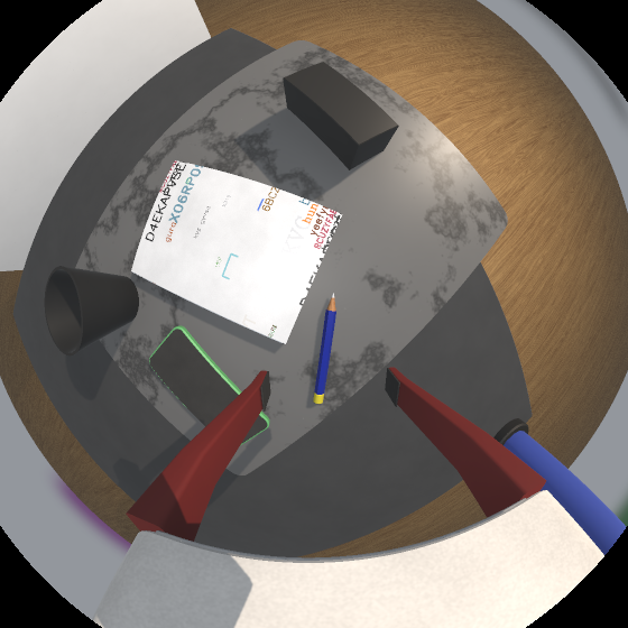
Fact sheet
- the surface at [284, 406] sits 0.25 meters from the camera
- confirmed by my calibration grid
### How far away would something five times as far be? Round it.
1.25 meters

